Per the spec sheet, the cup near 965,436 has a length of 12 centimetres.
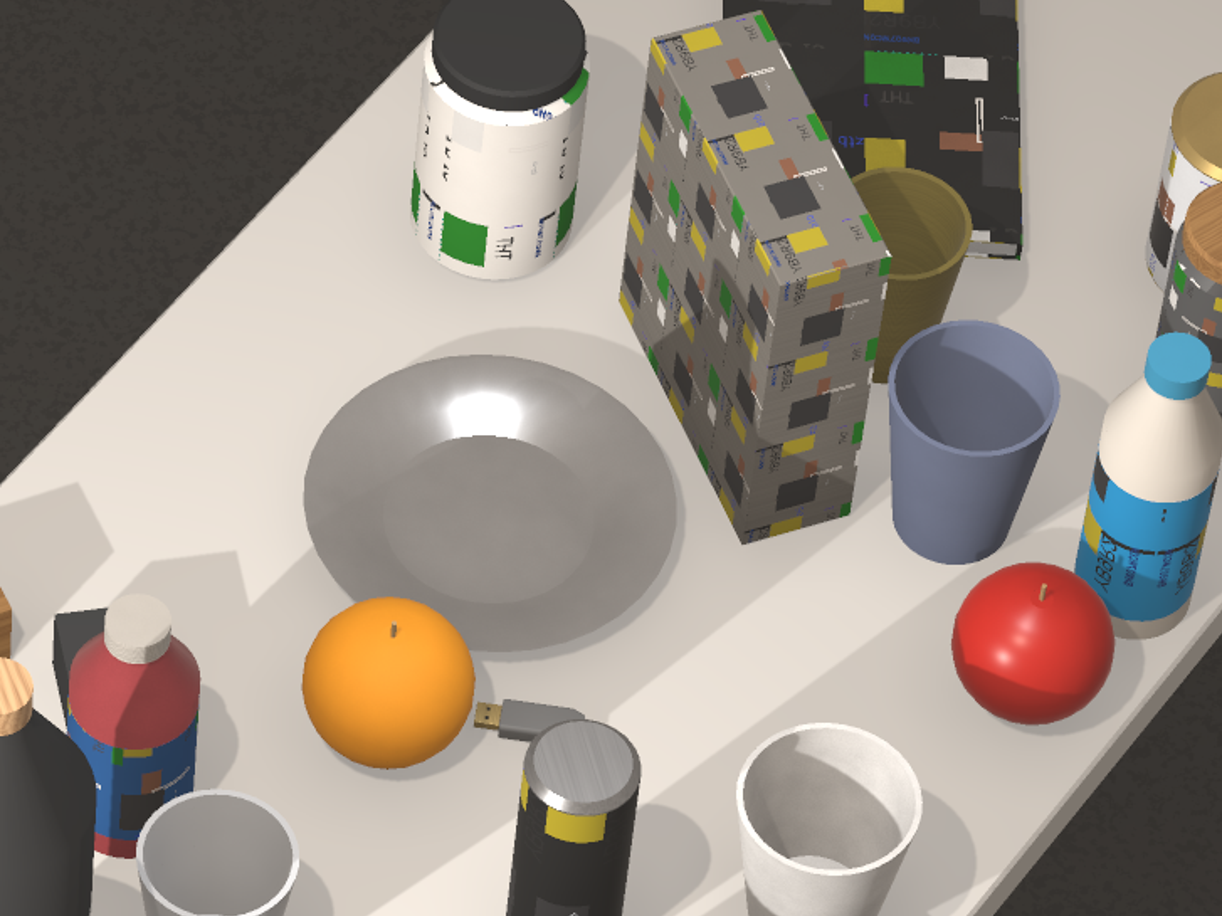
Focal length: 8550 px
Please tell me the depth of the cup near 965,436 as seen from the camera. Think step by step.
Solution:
Actual span = 12.0 cm (given)
Edge pixels: (972, 321), (979, 560)
Span in pixels = √((979 − 972)² + (560 − 321)²) = 239 px
Depth = focal length × actual span / span in pixels = 8550 × 12.0 / 239 = 429.3 cm
